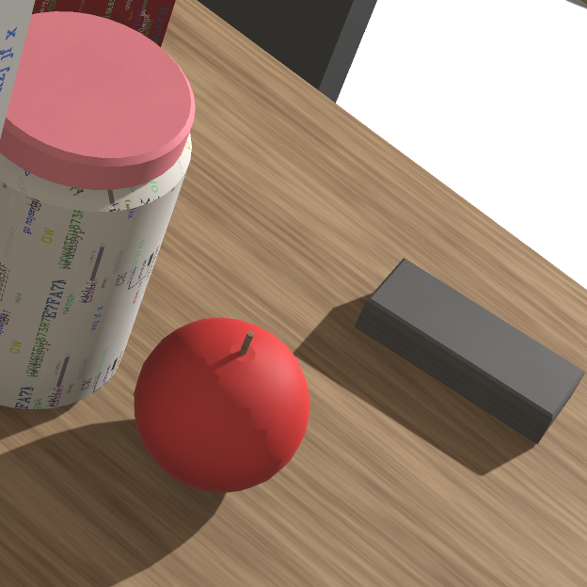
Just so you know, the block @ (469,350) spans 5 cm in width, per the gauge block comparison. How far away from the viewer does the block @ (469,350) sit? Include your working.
Real span = 5.0 cm, as given
Endpoints: (445, 385), (490, 313)
Span in pixels = sqrt((490 - 445)^2 + (385 - 313)^2) = 85 px
Focal length: about 2040 px
Distance = focal length * real span / span in pixels = 2040 * 5.0 / 85 = 120.0 cm
